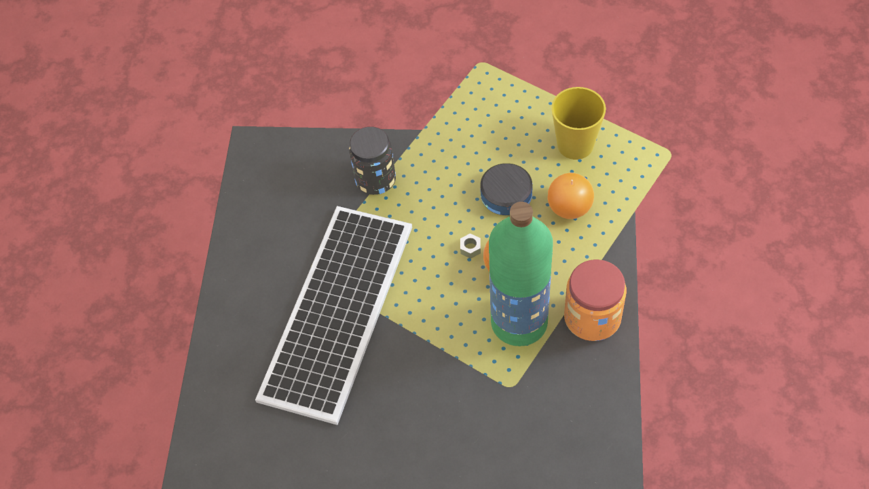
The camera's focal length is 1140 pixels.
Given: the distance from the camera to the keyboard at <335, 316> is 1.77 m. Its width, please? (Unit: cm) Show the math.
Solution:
Distance from the camera = 177.0 cm (as stated)
Opposite edges: (297, 299), (373, 328)
Apparent span = √((373 − 297)² + (328 − 299)²) = 81 px
True span = distance from the camera × apparent span / focal length = 177.0 × 81 / 1140 = 12.6 cm
